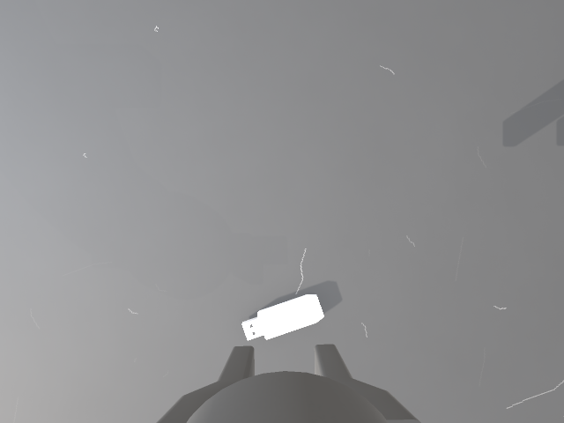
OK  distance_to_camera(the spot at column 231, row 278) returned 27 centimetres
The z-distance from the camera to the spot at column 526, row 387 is 27 centimetres.
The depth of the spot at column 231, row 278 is 27 centimetres.
